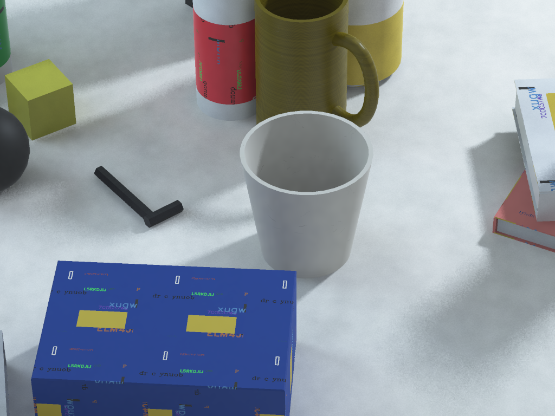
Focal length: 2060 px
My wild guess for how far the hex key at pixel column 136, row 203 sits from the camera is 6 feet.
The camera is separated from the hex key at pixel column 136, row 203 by 4.6 feet.
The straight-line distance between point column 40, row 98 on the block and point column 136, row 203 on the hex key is 0.4 feet.
